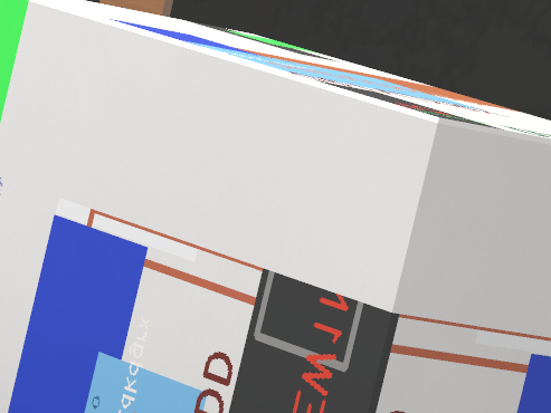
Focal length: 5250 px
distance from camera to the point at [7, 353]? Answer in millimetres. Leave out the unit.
826
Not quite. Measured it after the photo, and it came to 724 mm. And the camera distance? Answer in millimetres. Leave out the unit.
724
